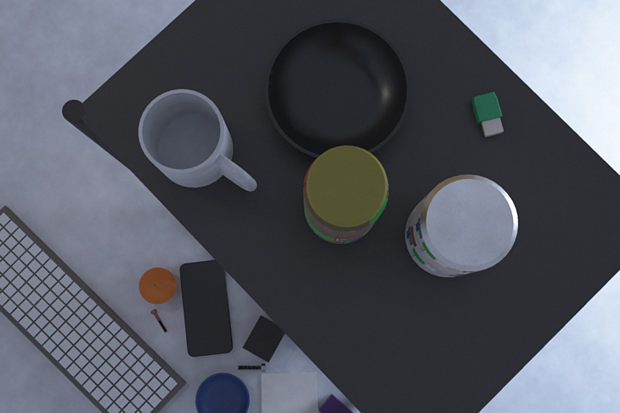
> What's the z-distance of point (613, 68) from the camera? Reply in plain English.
That's 1463 mm.
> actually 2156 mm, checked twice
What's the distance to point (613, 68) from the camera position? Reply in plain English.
It's 2156 mm away.
